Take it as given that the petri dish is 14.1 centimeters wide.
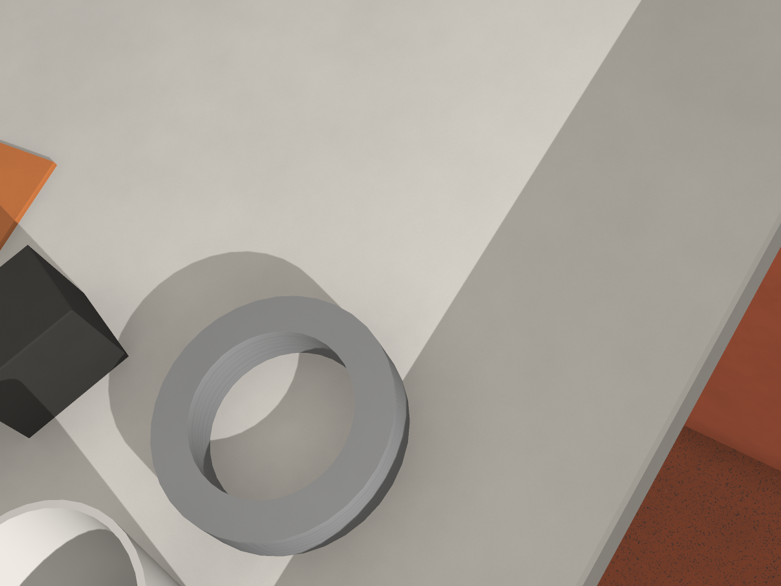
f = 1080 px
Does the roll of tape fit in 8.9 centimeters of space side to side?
Nope
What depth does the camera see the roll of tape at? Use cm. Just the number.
48.6
